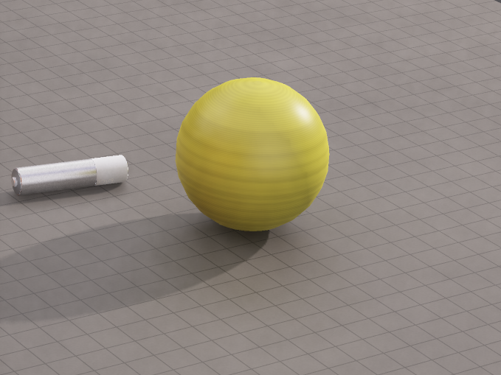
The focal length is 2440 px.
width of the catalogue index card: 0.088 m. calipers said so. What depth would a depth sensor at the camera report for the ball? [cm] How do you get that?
Real size ≈ 5.6 cm
Edges: (175, 154), (328, 154)
Apparent size = 328 − 175 = 153 px
Depth = focal length × real size ÷ apparent size = 2440 × 5.6 ÷ 153 = 89.3 cm
